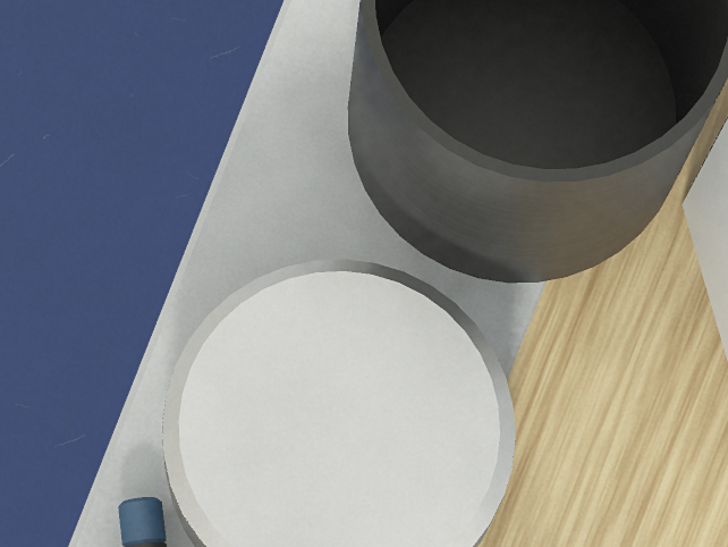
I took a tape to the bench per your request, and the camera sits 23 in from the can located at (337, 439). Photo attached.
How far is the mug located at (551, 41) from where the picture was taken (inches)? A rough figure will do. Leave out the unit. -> 25
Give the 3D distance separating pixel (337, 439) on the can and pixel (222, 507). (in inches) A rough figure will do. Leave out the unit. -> 1
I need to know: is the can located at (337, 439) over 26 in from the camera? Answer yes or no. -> no
